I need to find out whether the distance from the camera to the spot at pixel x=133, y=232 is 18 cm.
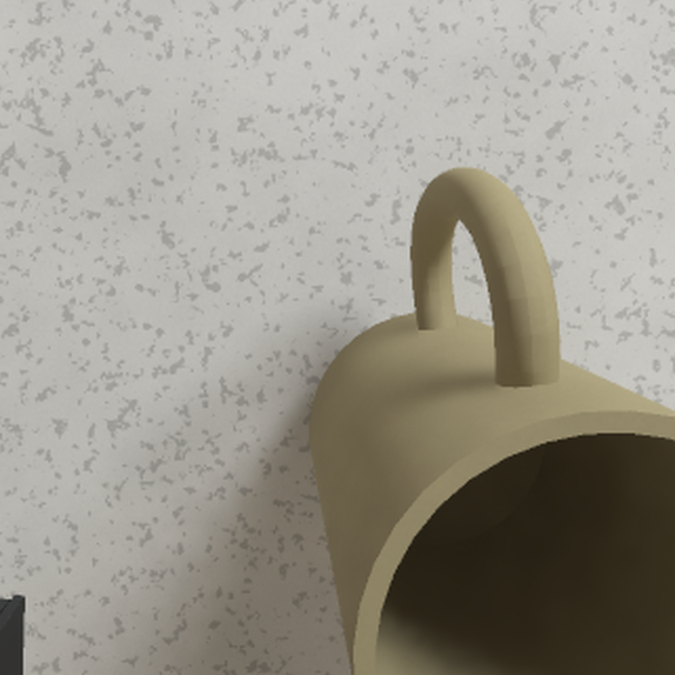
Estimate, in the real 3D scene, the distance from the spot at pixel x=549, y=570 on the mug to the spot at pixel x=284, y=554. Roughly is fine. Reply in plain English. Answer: The Euclidean distance from the spot at pixel x=549, y=570 on the mug to the spot at pixel x=284, y=554 measures 7 cm.
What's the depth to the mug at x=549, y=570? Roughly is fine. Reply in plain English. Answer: Relative to the camera, the mug at x=549, y=570 sits at a depth of 19 cm.
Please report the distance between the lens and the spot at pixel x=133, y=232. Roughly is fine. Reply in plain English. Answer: The distance from the camera to the spot at pixel x=133, y=232 is 21 cm.
